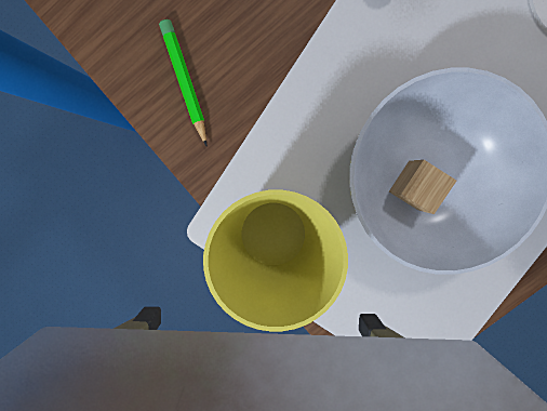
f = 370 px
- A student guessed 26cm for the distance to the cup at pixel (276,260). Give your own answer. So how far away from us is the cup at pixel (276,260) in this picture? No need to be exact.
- Roughly 33cm.
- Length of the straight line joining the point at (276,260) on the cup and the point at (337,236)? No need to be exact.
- Roughly 12cm in a straight line.
